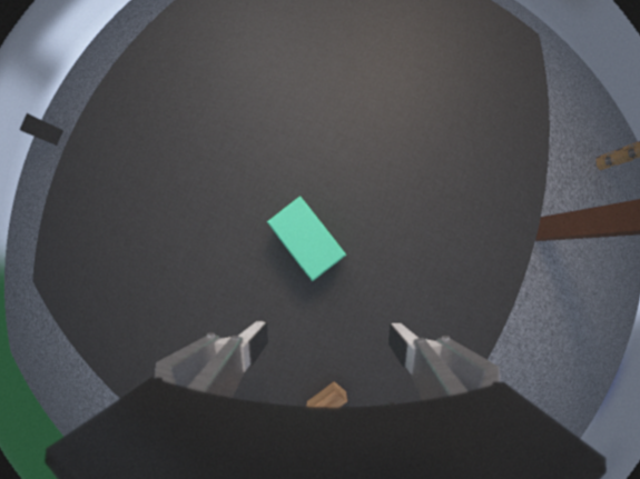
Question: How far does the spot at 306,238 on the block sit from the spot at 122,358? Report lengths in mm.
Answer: 337

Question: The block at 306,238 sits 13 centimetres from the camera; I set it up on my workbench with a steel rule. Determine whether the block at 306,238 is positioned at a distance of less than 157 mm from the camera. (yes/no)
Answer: Yes

